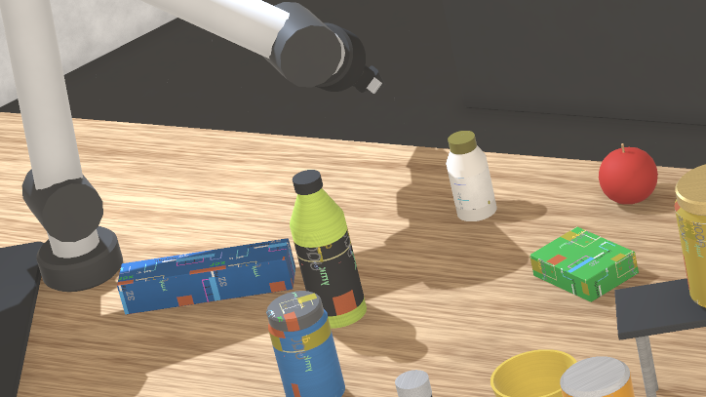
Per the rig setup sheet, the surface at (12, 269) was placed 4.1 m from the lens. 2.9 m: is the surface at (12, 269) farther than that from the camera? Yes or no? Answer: Yes
